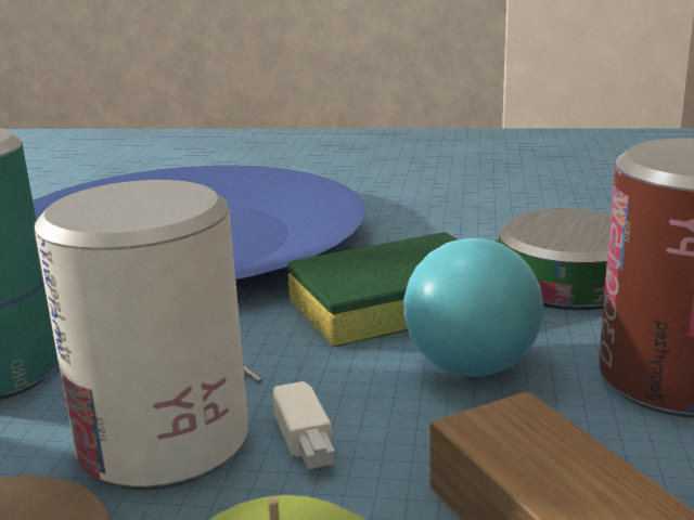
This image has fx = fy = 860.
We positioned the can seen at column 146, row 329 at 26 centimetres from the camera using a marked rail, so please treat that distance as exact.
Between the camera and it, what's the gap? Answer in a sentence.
I'll go with the given 26 centimetres.
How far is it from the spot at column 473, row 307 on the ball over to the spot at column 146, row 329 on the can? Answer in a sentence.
I get 12.1 centimetres.
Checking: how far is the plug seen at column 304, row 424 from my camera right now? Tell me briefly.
29.7 centimetres from the camera.
